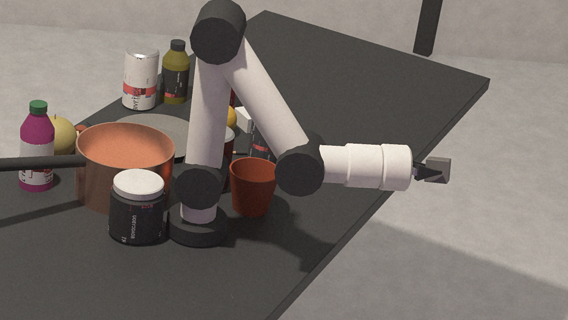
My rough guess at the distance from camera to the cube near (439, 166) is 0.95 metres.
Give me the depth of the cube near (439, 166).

1.91 metres.

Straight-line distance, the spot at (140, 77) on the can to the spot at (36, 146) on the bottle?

0.38 metres.

